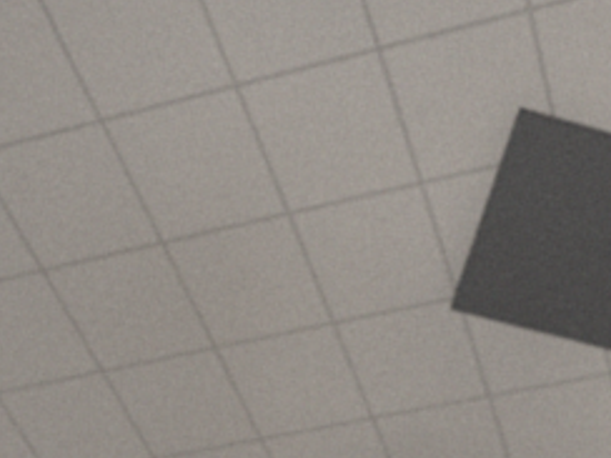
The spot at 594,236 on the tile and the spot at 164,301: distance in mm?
In the real scene, the spot at 594,236 on the tile and the spot at 164,301 are separated by 98mm, point to point.
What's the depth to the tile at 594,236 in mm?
The distance between the lens and the tile at 594,236 is 151mm.
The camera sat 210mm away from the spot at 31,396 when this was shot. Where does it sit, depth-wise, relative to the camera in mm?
The distance between the lens and the spot at 31,396 is 210mm.
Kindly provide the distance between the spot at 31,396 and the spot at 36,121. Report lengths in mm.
Taking depth into account, the spot at 31,396 and the spot at 36,121 are 77mm apart.
